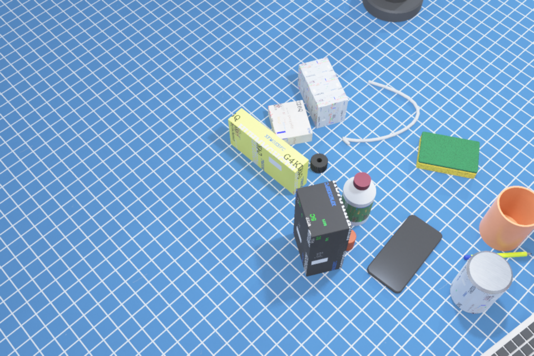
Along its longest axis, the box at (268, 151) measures 19.2 cm.
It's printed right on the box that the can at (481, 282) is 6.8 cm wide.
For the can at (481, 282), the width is 6.8 cm.
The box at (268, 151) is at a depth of 100.8 cm.
